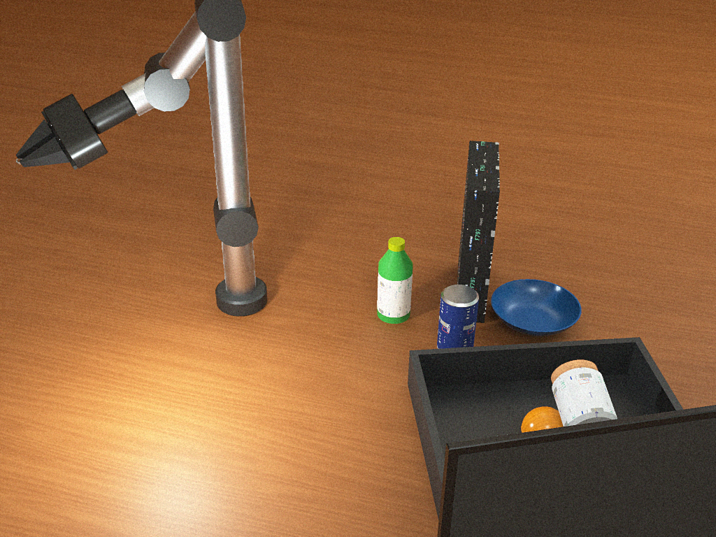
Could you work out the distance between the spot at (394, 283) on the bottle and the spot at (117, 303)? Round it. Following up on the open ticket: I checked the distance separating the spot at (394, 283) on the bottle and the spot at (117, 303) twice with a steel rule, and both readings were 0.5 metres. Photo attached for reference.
0.5 metres
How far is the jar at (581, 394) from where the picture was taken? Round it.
about 1.2 metres
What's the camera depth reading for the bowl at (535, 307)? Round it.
about 1.5 metres
